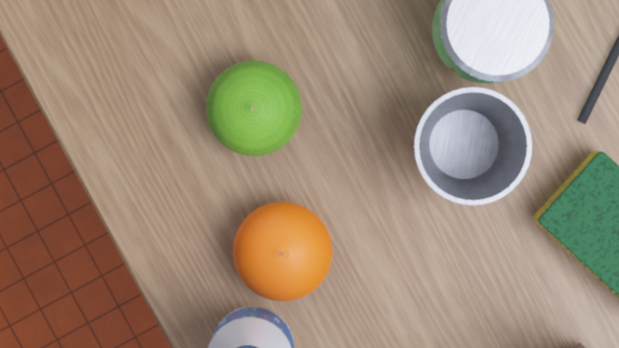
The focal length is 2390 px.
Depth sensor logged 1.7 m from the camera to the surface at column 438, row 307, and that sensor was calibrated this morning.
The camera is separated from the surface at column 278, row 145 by 1.7 m.
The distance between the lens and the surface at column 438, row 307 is 1.7 m.
